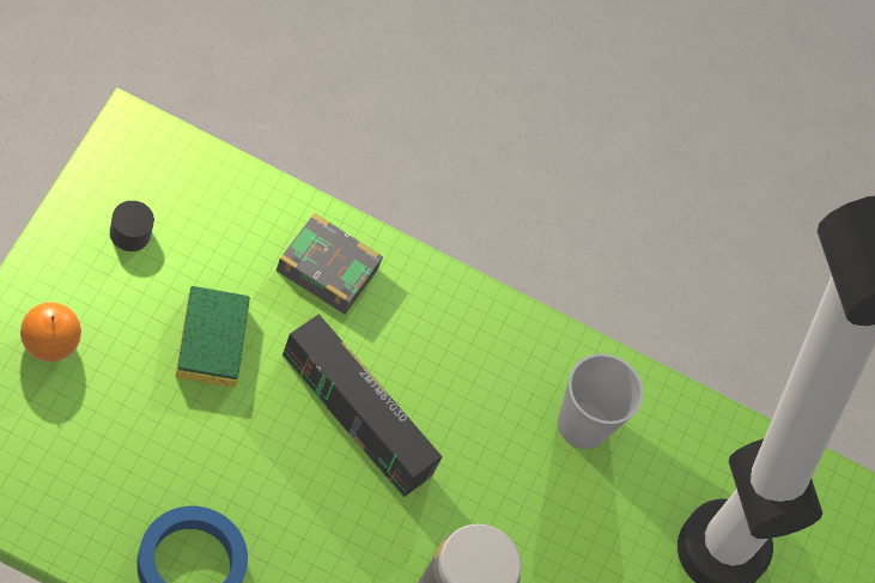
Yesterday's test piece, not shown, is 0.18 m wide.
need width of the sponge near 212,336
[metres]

0.06 m

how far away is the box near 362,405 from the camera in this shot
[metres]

2.4 m

